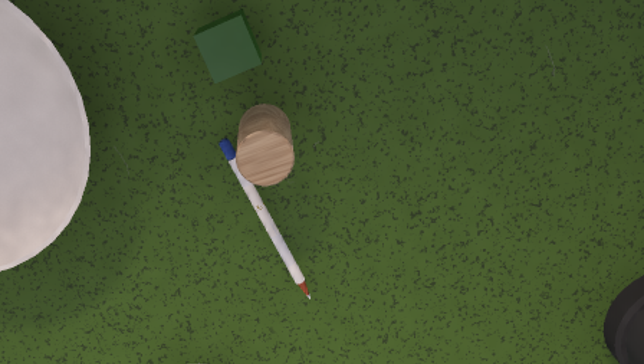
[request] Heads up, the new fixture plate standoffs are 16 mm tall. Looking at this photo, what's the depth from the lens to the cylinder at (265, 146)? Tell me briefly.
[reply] The scene depth at the cylinder at (265, 146) is 364 mm.
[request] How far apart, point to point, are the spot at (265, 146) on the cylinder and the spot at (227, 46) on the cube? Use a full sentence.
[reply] A straight line from the spot at (265, 146) on the cylinder to the spot at (227, 46) on the cube would be 62 mm long.
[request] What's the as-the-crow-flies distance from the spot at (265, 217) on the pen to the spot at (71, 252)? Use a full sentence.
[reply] The vector from the spot at (265, 217) on the pen to the spot at (71, 252) has a length of 140 mm.
